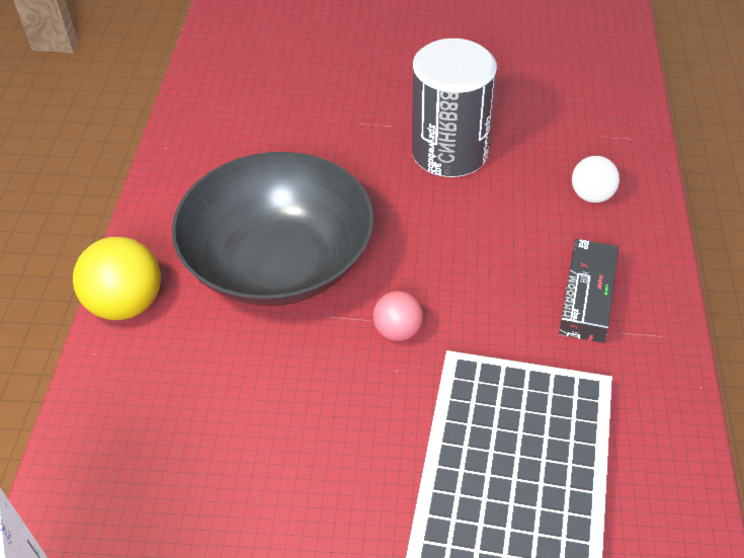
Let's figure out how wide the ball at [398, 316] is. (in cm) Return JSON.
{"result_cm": 3.8}

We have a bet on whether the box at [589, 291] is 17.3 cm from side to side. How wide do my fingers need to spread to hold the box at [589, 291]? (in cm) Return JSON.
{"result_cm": 3.6}

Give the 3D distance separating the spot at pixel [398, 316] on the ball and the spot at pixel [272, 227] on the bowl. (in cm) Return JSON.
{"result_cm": 16.8}

